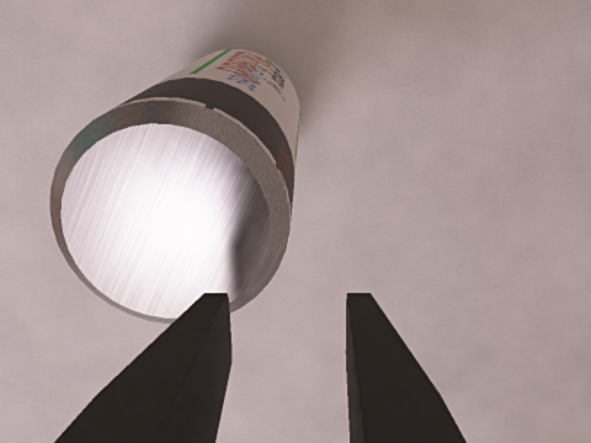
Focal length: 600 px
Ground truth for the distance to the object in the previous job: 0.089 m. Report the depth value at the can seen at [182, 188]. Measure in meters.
0.126
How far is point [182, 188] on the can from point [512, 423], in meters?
0.255
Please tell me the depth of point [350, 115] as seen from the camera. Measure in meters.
0.254
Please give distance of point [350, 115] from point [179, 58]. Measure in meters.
0.075
